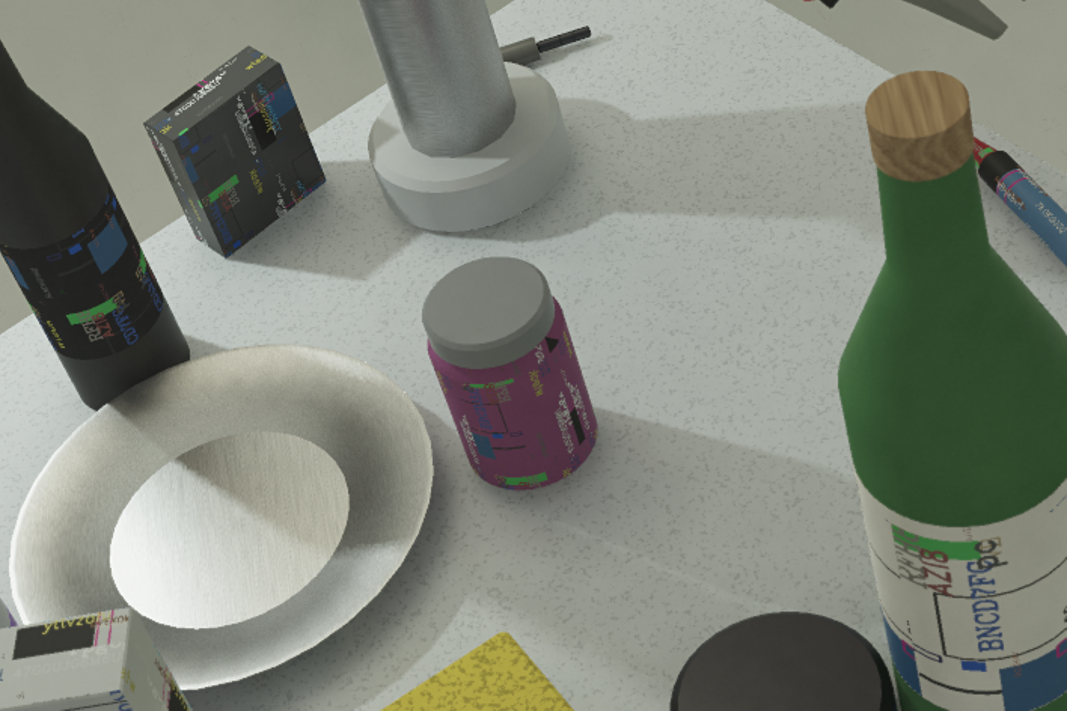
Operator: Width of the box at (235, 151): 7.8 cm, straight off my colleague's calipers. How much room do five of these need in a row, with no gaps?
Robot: 39 cm
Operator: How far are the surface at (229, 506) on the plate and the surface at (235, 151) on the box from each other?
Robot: 20.3 cm
